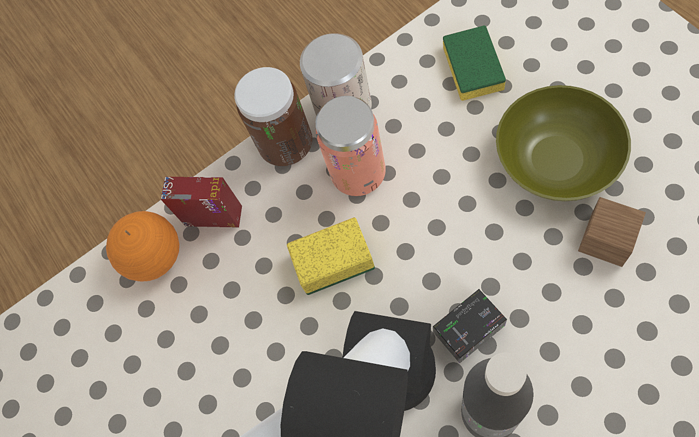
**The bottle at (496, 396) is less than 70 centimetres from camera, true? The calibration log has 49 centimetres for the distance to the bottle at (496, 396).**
Yes.

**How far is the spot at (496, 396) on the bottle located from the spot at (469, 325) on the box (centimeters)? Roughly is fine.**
18 centimetres.

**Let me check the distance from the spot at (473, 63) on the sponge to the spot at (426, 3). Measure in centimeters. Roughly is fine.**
114 centimetres.

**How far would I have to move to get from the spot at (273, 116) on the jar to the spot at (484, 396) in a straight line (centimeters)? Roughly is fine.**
35 centimetres.

